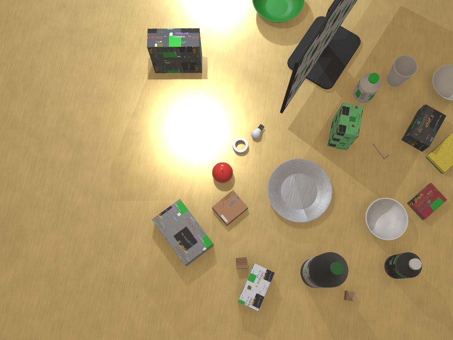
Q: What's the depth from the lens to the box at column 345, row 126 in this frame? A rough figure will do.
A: 147 cm
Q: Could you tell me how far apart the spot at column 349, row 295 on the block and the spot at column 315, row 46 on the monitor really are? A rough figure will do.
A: 71 cm
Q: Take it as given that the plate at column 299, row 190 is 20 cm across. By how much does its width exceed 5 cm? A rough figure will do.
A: 15 cm
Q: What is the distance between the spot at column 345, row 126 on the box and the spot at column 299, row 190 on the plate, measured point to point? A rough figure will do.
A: 25 cm
